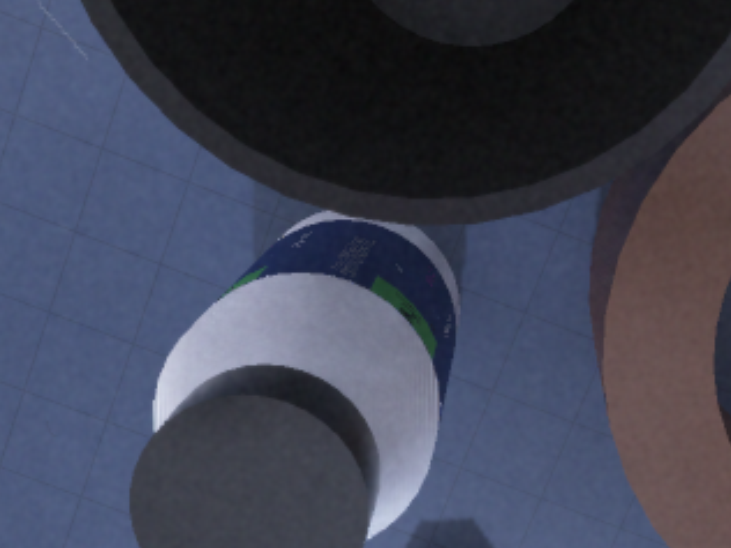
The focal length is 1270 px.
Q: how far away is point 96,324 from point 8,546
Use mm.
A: about 54mm
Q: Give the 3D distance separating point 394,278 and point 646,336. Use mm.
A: about 43mm
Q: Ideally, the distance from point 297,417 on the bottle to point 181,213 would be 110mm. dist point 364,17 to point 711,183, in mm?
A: about 70mm
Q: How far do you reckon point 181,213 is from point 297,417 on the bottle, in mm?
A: about 111mm
